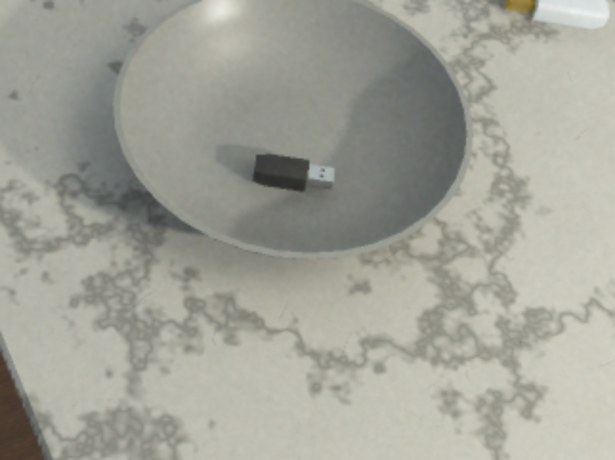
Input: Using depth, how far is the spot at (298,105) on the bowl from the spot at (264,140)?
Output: About 28 mm apart.
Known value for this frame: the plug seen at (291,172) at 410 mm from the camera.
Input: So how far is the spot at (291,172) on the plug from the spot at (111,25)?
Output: It comes to 134 mm.
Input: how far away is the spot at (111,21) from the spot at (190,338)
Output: I get 186 mm.
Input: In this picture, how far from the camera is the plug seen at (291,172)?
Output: The camera is 410 mm from the plug seen at (291,172).
